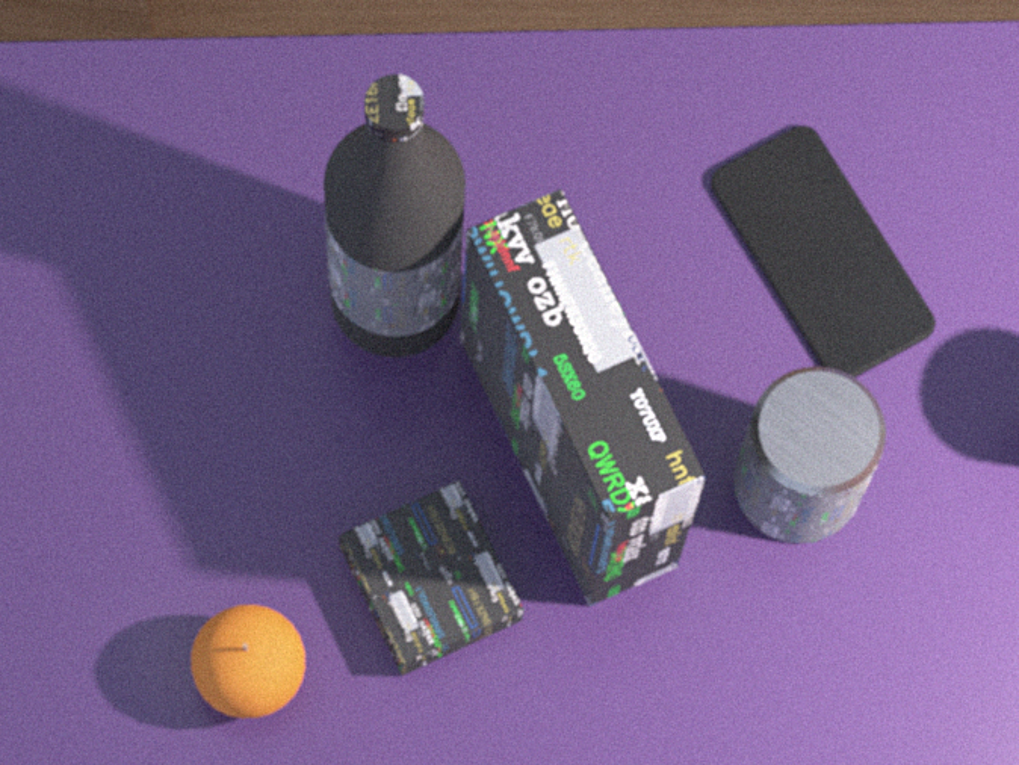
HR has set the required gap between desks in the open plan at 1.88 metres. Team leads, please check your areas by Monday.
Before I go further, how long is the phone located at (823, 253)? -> 0.15 metres
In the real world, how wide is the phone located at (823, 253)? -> 0.07 metres
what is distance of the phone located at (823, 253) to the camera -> 2.02 metres
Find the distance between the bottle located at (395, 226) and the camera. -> 1.81 metres
